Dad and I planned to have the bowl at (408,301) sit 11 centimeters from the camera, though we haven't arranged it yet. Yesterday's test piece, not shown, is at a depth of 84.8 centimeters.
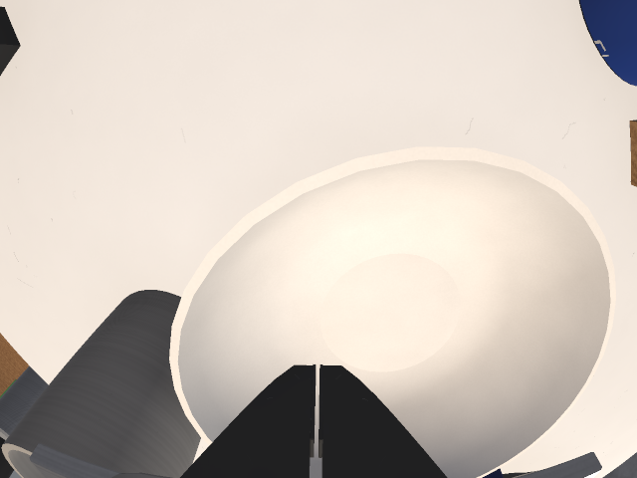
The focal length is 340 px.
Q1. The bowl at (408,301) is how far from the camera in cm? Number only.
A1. 14.5

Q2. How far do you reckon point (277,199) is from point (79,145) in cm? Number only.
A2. 11.6

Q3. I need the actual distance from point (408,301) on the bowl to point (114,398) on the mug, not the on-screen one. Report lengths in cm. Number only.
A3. 12.3

